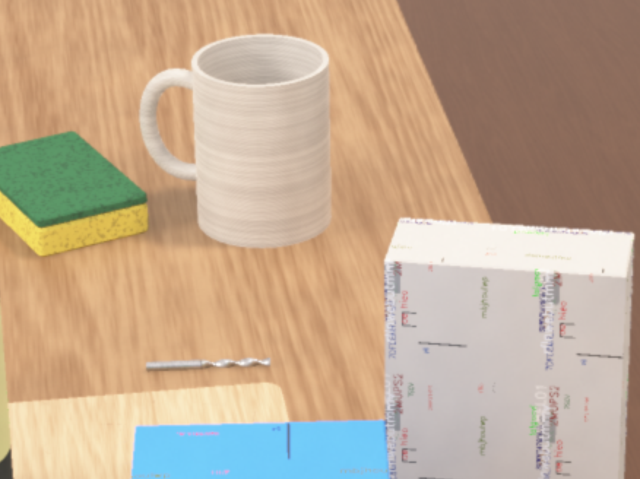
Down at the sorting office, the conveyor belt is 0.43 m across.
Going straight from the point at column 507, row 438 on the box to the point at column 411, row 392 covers 0.044 m.
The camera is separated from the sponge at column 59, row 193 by 1.536 m.
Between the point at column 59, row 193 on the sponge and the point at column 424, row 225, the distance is 0.466 m.
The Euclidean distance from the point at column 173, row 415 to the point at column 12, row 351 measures 0.113 m.
